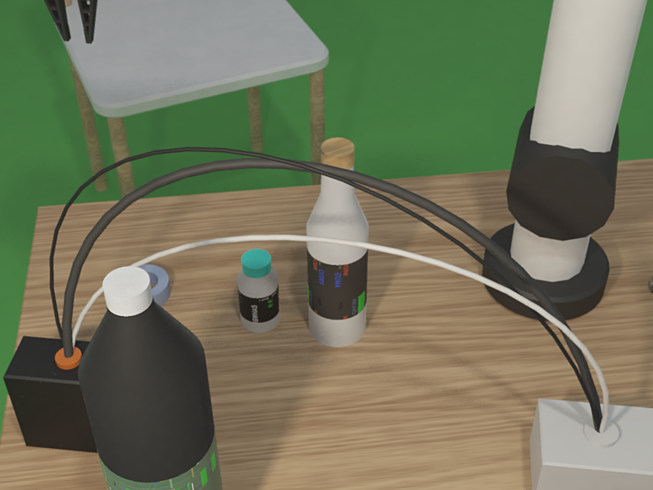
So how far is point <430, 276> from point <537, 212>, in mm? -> Roughly 175 millimetres in a straight line.
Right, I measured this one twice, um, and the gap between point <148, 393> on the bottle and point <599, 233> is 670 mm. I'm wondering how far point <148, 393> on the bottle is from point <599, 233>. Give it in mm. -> No need to estimate: it's 670 millimetres.
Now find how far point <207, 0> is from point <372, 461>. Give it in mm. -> Straight line: 1274 millimetres.
